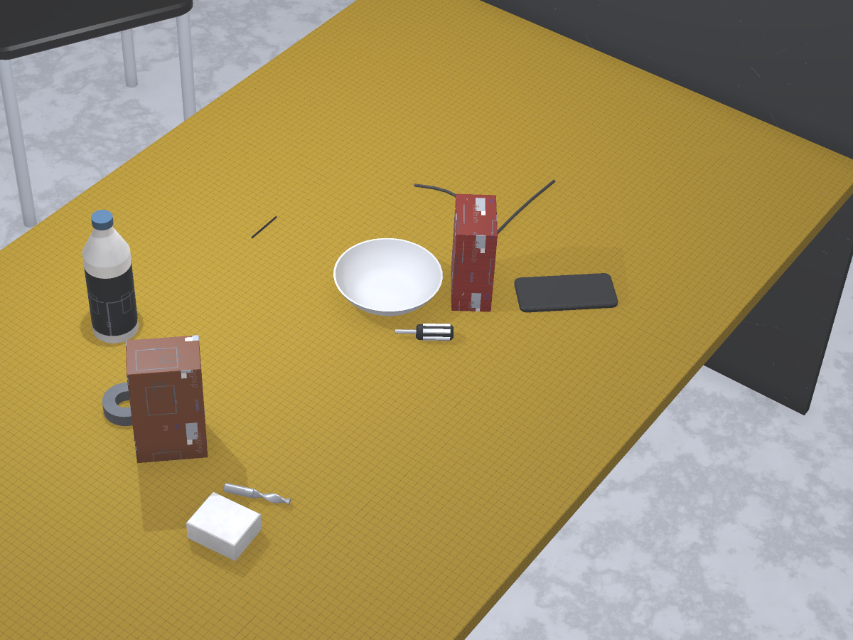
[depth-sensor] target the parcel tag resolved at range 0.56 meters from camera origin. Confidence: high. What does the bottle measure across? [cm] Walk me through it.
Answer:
Depth ~ 241.6 cm
Edge pixels: (86, 279), (132, 273)
Apparent size = sqrt((132 - 86)**2 + (279 - 273)**2) = 46 px
Focal length ~ 1680 px
True size = depth * apparent size / focal length = 241.6 * 46 / 1680 = 6.6 cm
